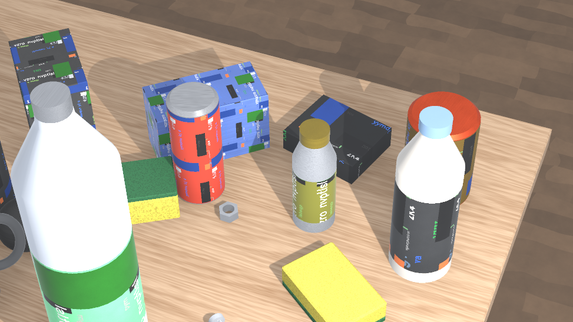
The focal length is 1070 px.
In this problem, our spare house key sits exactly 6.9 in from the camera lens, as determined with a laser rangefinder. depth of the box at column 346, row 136 Its depth is about 46.2 in.
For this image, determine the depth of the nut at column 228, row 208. About 44.6 in.
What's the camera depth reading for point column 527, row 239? Somewhere near 89.9 in.
